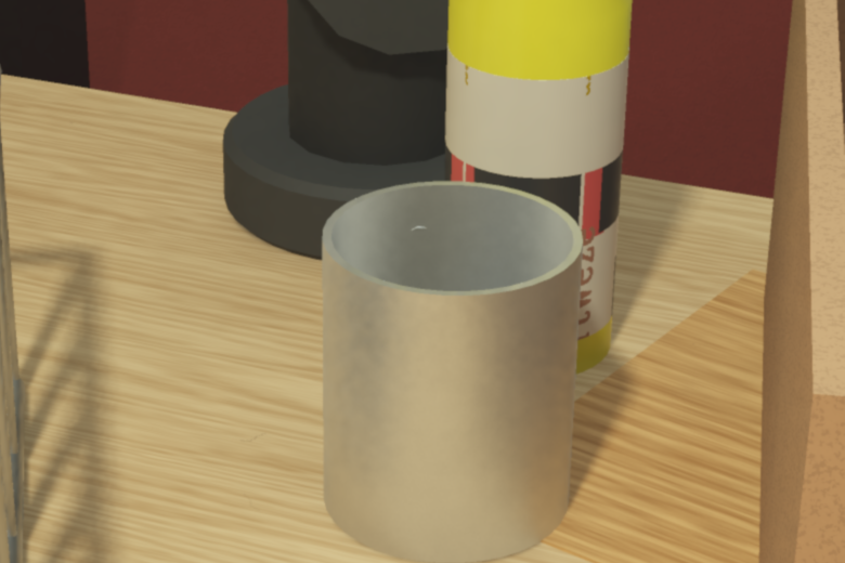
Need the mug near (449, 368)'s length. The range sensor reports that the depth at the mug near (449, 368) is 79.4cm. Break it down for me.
Distance from the camera = 79.4 cm, as given
Edge pixels: (452, 182), (452, 562)
Size in pixels = 562 − 182 = 380 px
Focal length ≈ 2340 px
Physical size = distance from the camera × size in pixels ÷ focal length = 79.4 × 380 ÷ 2340 = 12.9 cm
